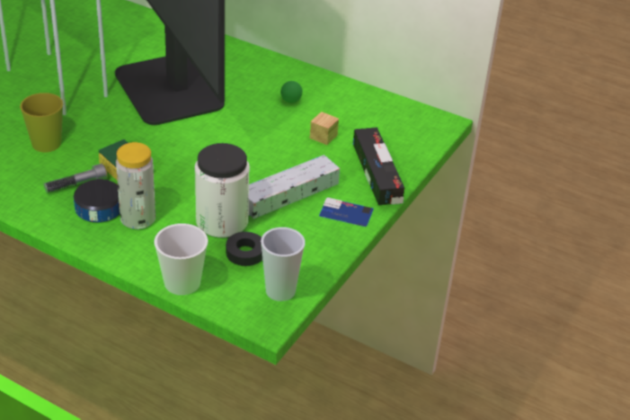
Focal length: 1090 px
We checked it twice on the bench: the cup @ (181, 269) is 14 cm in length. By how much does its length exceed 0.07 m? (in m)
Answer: That would be 0.07 m.
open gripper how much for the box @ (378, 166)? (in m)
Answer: 0.07 m wide.
